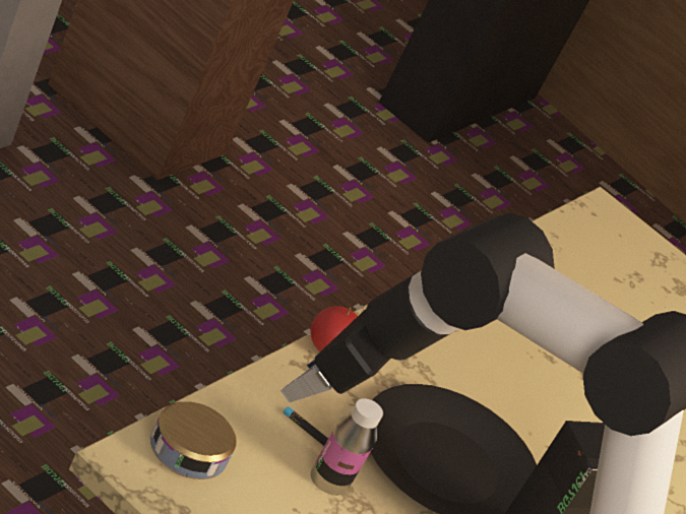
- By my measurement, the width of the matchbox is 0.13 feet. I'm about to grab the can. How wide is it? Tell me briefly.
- 0.3 feet wide.
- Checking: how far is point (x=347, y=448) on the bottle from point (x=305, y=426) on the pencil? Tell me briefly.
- Approximately 0.4 feet.
